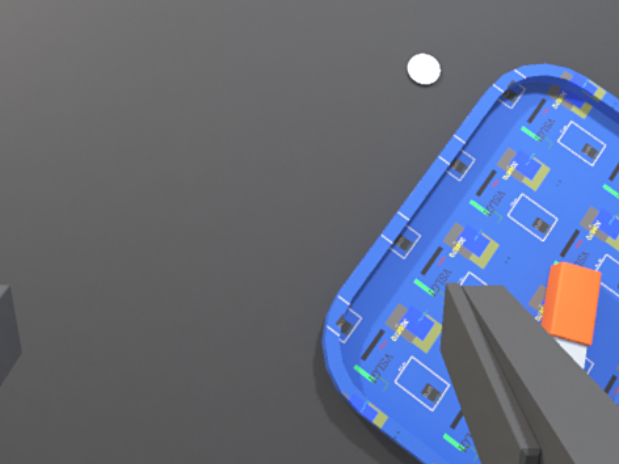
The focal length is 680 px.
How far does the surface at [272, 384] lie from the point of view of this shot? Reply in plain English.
Looks like 35.9cm.

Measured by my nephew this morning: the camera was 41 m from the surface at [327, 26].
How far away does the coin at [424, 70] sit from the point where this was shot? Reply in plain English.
Estimated at 40.9cm.

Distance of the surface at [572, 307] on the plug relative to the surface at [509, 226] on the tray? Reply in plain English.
5.5cm

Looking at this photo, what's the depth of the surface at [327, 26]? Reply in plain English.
It looks closer to 41cm, so I'd double-check that 41 m.

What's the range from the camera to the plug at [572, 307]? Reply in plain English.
Roughly 36.8cm from the viewpoint.

